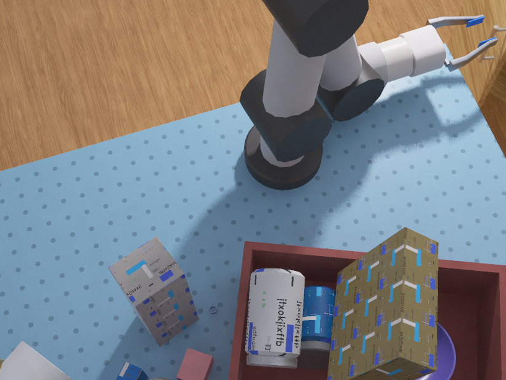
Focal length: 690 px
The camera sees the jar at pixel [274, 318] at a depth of 0.96 m.
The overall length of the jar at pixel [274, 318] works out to 0.14 m.
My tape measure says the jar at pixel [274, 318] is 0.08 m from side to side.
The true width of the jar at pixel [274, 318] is 0.08 m.
